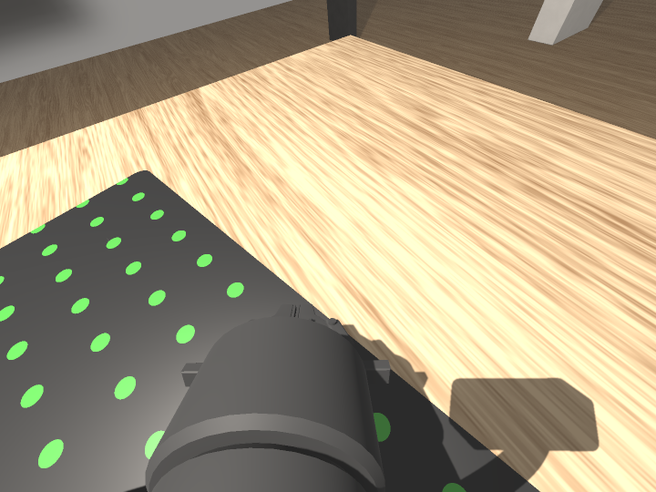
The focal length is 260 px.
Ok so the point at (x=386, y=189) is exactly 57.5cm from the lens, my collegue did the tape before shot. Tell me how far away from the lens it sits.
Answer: 57.5cm.
